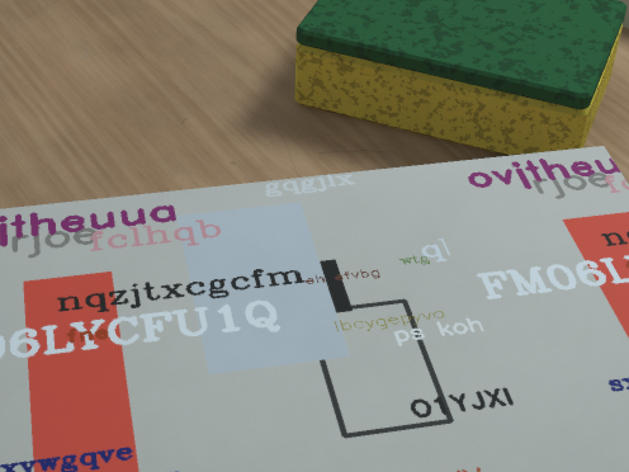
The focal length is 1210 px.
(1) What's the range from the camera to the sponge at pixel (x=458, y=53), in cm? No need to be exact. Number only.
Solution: 41
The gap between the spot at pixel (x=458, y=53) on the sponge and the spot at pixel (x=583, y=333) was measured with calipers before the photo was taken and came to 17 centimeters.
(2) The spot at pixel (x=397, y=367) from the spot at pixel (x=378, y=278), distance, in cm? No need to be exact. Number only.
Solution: 3
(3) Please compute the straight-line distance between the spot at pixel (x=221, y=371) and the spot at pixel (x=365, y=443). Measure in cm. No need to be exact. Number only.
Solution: 4
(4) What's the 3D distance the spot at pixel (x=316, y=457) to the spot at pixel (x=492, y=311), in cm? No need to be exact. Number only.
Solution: 6
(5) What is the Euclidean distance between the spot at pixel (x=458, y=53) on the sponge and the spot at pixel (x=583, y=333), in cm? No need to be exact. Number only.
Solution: 17
